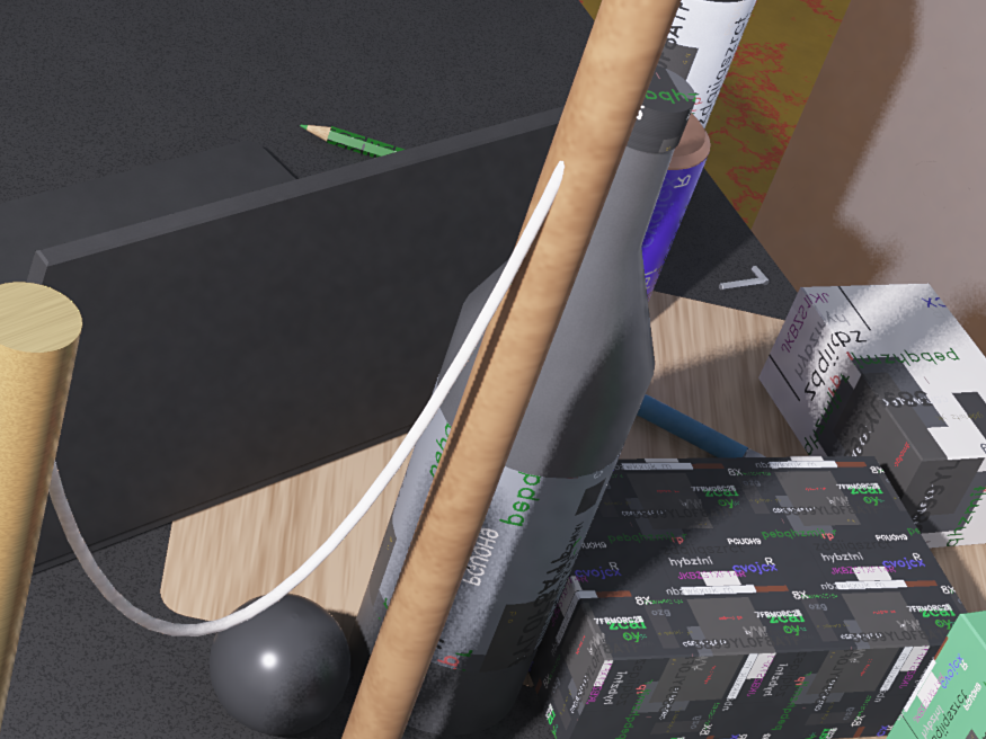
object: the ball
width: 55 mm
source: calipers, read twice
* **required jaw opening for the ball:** 55 mm
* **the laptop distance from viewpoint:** 838 mm
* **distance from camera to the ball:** 847 mm
